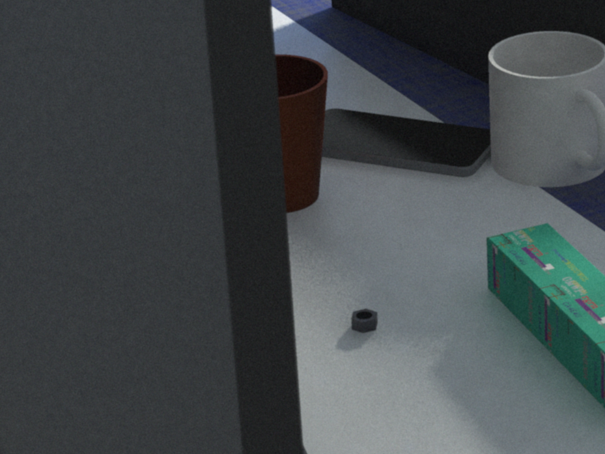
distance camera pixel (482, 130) The depth is 1.77 meters.
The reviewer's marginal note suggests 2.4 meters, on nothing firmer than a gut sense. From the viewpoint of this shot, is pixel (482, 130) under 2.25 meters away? Yes.
